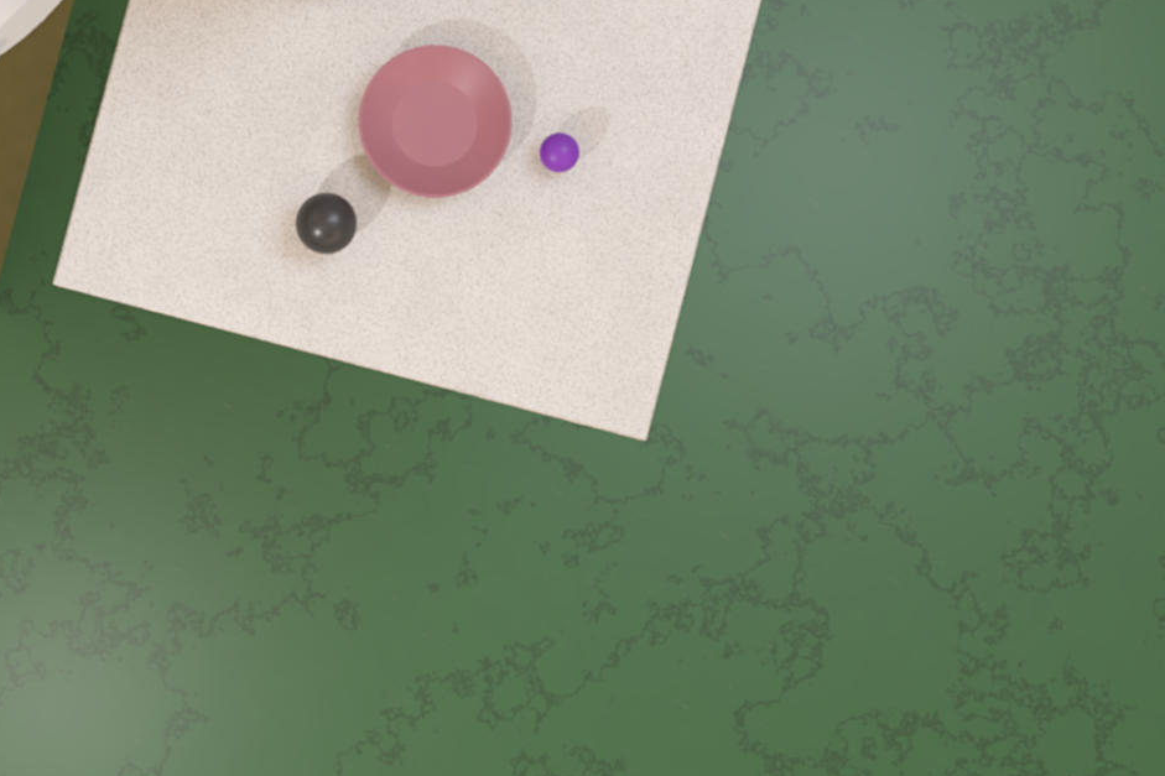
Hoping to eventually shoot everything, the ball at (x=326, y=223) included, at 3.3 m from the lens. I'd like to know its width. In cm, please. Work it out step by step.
Depth ≈ 252.9 cm
Edges: (304, 201), (347, 244)
Span in pixels = sqrt((347 - 304)^2 + (244 - 201)^2) = 61 px
Focal length ≈ 2800 px
True span = depth * span in pixels / focal length = 252.9 * 61 / 2800 = 5.5 cm
